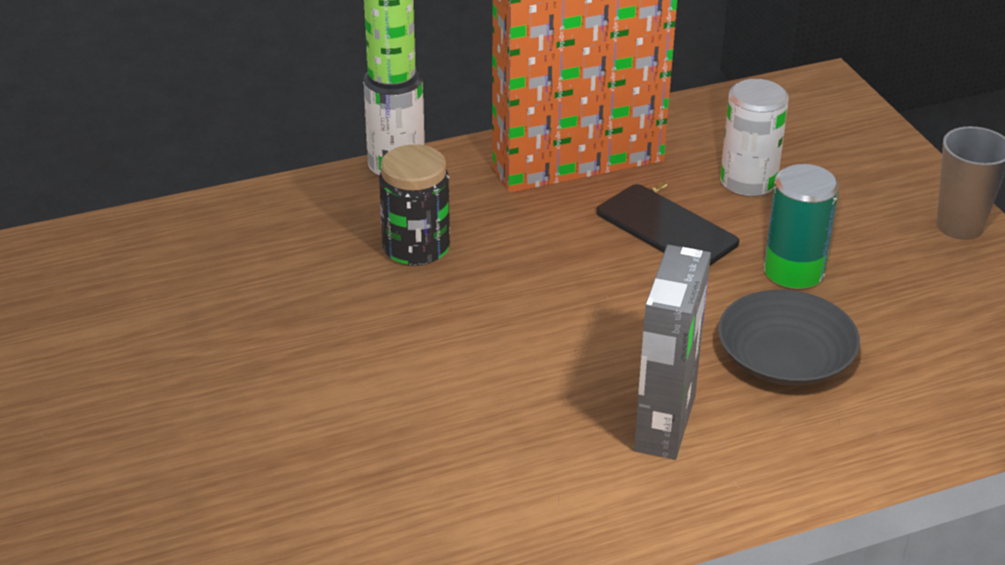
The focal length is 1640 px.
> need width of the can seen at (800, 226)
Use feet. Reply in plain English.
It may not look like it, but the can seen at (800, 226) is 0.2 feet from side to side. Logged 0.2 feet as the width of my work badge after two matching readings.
Based on your figure, 0.2 feet.
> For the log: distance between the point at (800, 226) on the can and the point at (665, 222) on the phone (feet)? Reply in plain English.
Straight line: 0.6 feet.
